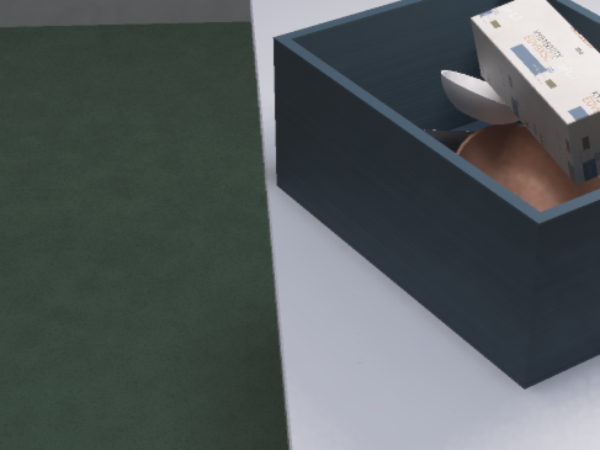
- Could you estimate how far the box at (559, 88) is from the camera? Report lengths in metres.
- Maybe 1.4 m.
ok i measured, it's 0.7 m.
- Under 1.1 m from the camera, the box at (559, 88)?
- yes
